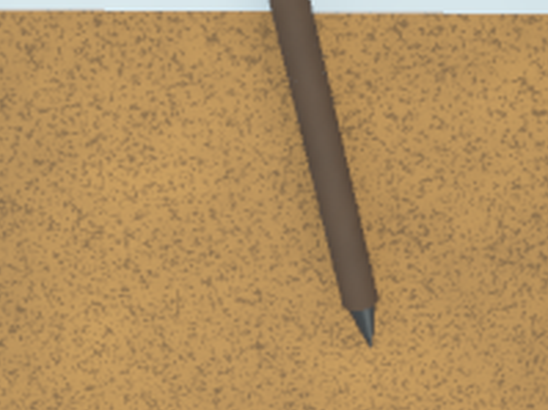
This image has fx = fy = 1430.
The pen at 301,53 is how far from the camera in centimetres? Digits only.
33.6
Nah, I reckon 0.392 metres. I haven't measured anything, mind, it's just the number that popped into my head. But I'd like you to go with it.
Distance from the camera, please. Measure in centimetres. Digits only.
33.6
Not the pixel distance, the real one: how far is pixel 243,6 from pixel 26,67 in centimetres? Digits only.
5.6
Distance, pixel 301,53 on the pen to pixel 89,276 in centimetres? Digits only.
8.7
